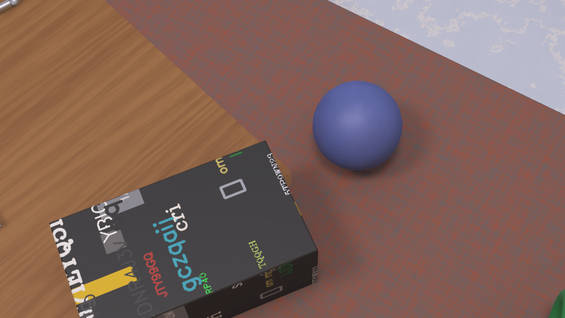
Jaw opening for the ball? 65 millimeters
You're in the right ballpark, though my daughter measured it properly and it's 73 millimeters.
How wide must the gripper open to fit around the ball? 73 millimeters
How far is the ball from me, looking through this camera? 698 millimeters
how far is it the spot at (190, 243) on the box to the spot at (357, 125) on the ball 162 millimeters
